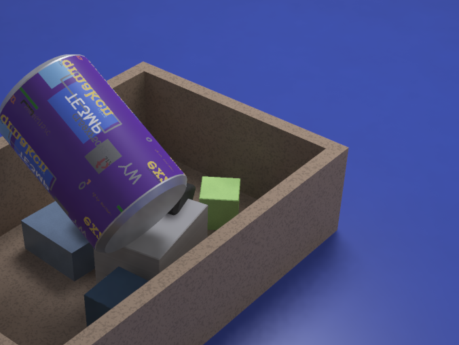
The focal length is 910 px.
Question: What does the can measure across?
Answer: 72 millimetres

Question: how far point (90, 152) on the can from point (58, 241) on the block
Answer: 115 millimetres

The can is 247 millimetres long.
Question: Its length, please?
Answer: 247 millimetres

